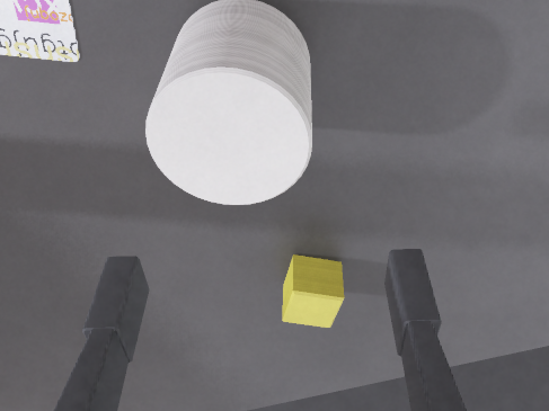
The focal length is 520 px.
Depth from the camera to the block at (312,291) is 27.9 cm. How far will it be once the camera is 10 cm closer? 17.9 cm
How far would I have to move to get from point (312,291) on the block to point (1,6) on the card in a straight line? around 19.1 cm
